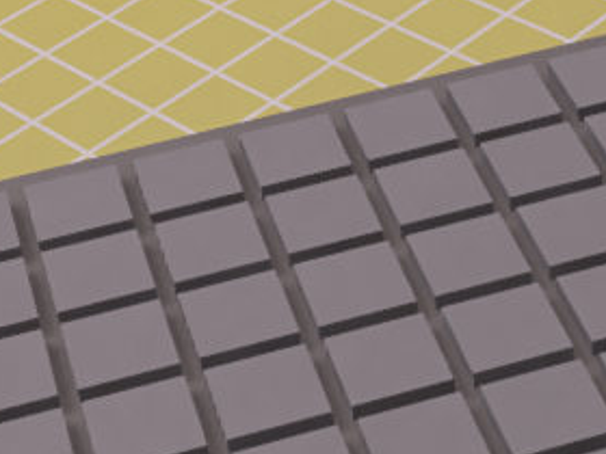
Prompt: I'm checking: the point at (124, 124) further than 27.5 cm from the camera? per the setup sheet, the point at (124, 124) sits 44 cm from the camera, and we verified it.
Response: yes

